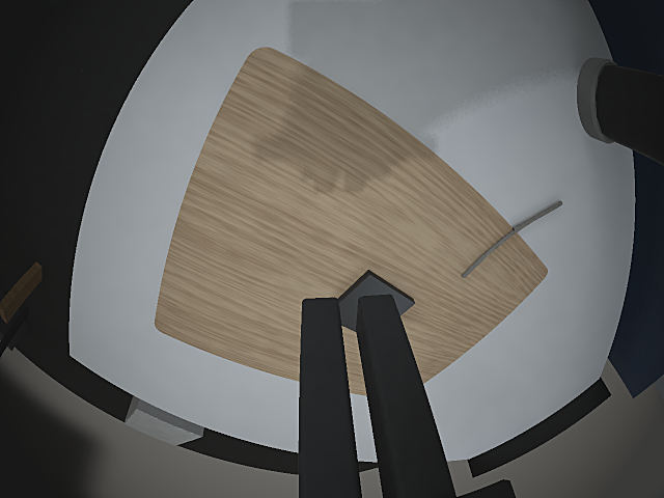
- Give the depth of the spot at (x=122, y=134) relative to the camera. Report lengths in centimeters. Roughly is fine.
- 15cm.
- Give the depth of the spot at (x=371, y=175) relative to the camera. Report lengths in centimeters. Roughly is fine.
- 19cm.
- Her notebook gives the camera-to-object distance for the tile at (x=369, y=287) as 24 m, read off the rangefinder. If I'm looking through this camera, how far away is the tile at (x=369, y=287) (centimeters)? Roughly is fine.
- About 24cm, going by the photo. Is 24 m a typo?
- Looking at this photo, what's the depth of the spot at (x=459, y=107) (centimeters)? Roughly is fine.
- 16cm.
